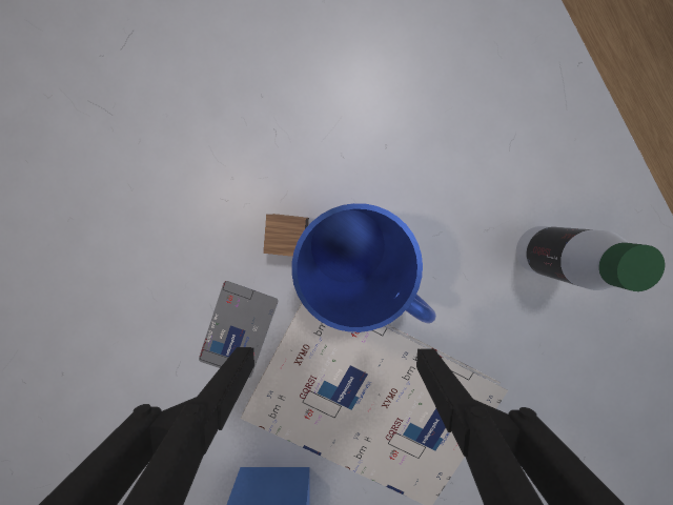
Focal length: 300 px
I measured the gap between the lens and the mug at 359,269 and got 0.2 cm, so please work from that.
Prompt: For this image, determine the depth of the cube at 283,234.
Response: 24.1 cm

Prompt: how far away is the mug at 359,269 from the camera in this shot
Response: 0.2 cm can't be right. It looks like about 27.4 cm.

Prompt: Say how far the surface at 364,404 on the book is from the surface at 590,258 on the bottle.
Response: 21.9 cm

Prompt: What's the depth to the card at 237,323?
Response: 28.4 cm

